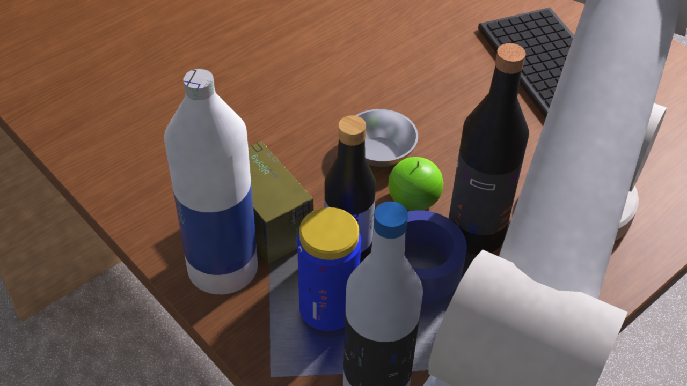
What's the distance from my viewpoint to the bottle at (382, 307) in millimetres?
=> 883 millimetres
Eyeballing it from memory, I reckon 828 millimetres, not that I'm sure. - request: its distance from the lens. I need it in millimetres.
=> 883 millimetres
